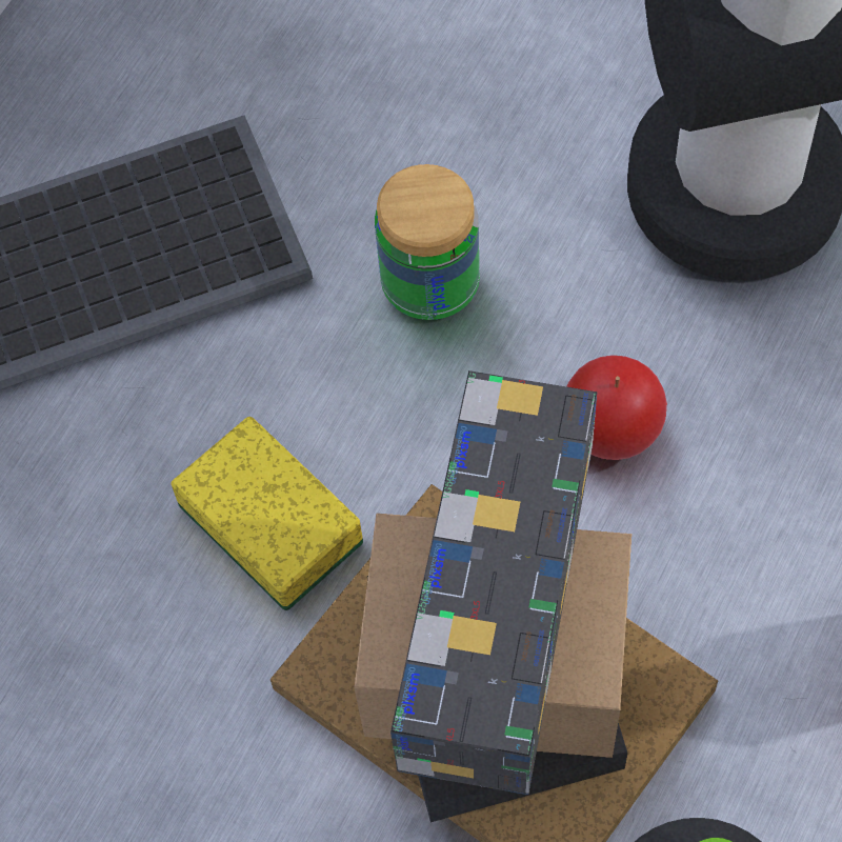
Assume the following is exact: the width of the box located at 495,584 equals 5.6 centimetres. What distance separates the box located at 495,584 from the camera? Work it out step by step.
Actual size: about 5.6 cm (given)
Edges: (425, 568), (564, 594)
Size in the image = sqrt((564 - 425)^2 + (594 - 568)^2) = 141 px
Focal length: about 2030 px
Distance = focal length * actual size / size in the image = 2030 * 5.6 / 141 = 80.6 cm
